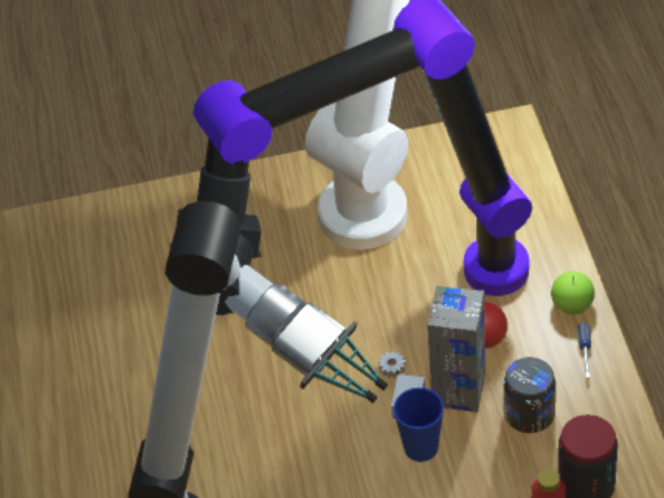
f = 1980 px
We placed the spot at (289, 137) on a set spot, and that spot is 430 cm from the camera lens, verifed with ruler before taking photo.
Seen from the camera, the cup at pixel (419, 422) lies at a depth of 297 cm.
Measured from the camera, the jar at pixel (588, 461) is 280 cm away.
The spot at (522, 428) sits 297 cm from the camera.
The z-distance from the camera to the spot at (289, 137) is 430 cm.
